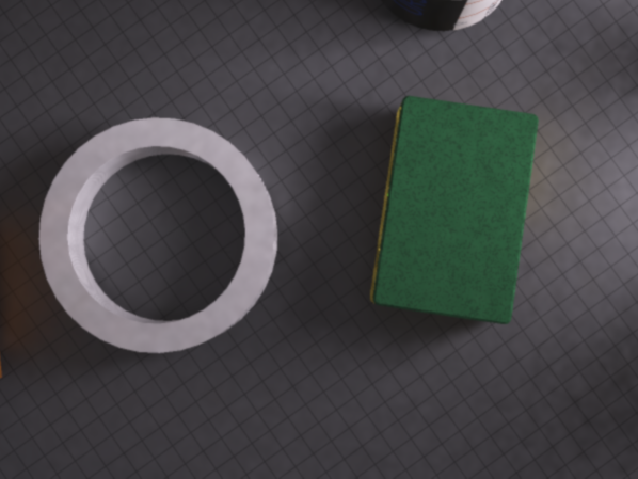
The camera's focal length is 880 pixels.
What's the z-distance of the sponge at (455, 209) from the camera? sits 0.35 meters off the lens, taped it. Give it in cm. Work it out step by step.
Depth: about 35.0 cm (from the question)
No estimate is needed, so the answer is 35.0 cm.
